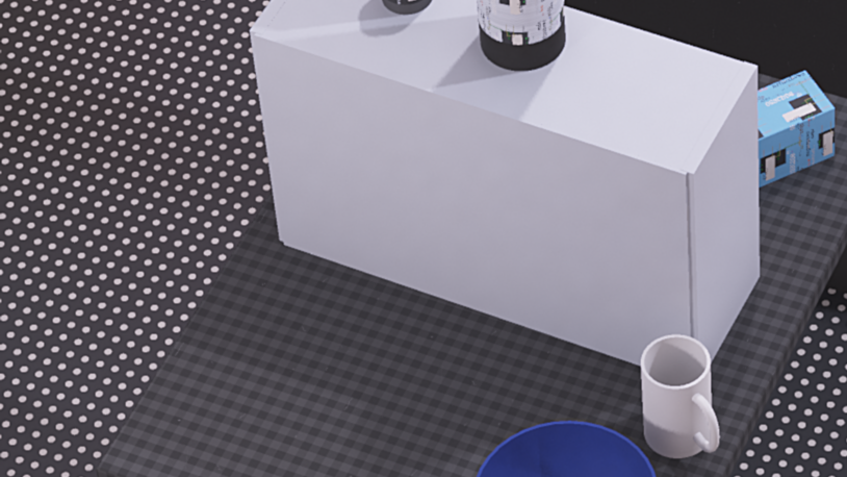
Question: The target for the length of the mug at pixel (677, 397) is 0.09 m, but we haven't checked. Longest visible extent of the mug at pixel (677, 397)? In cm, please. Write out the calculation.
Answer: Depth ≈ 418.9 cm
Endpoints: (675, 335), (683, 457)
Size in pixels = sqrt((683 - 675)^2 + (457 - 335)^2) = 122 px
Focal length ≈ 4080 px
Actual size = depth * size in pixels / focal length = 418.9 * 122 / 4080 = 12.5 cm
